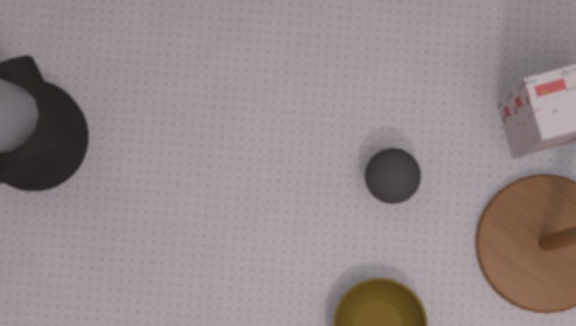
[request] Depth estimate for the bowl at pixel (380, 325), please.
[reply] 5.1 ft
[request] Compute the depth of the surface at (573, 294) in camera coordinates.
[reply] 5 ft
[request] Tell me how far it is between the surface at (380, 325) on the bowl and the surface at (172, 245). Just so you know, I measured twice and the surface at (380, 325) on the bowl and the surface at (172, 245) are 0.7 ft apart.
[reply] 0.7 ft
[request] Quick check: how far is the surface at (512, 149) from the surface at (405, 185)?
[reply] 0.4 ft
